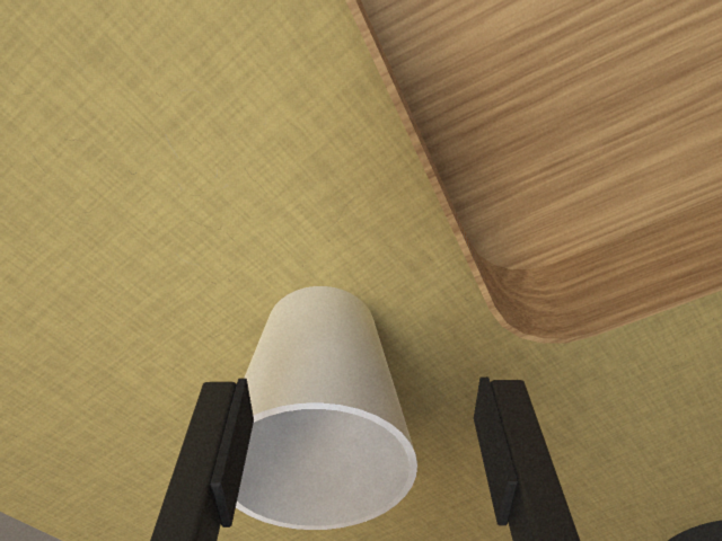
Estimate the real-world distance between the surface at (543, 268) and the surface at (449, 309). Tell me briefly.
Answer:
Roughly 2 inches in a straight line.
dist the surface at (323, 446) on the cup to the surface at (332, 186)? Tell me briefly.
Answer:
Approximately 4.8 inches.
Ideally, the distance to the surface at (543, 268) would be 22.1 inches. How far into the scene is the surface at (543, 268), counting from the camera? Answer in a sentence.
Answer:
It's roughly 10 inches from the lens.
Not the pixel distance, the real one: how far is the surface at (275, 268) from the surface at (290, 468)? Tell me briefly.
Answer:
Just about 3.6 inches.
